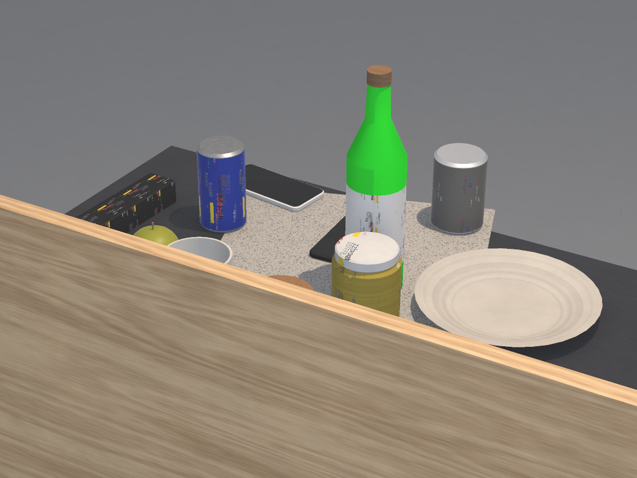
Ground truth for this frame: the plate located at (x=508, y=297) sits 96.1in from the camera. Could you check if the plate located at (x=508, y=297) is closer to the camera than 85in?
no
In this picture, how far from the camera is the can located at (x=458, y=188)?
102.2in
